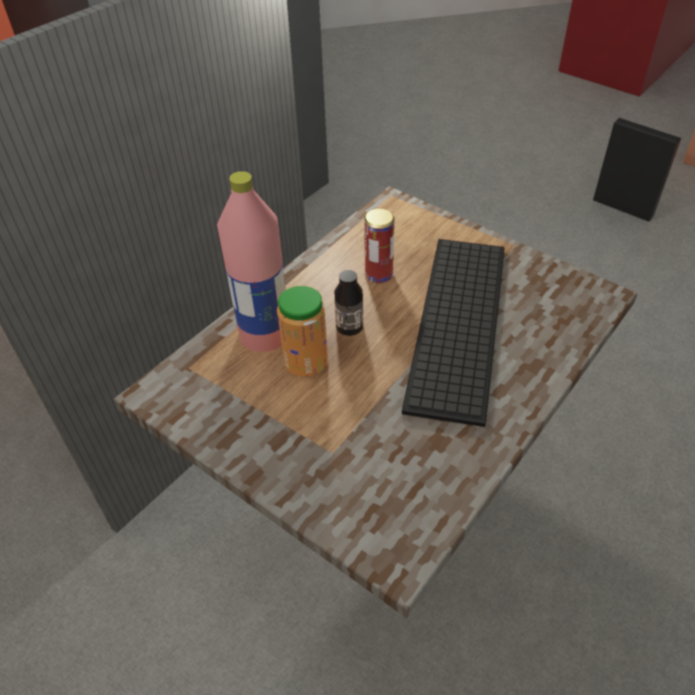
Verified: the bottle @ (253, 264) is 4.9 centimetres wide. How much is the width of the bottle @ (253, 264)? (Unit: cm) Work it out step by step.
Real size: about 4.9 cm (from the question)
So the width is 4.9 cm.
